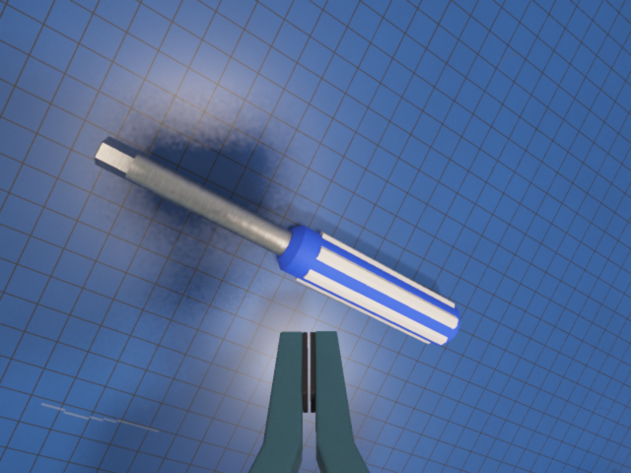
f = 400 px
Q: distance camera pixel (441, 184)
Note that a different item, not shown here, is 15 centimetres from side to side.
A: Roughly 16.3 centimetres.
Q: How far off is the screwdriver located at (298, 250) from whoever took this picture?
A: 13.2 centimetres, roughly.
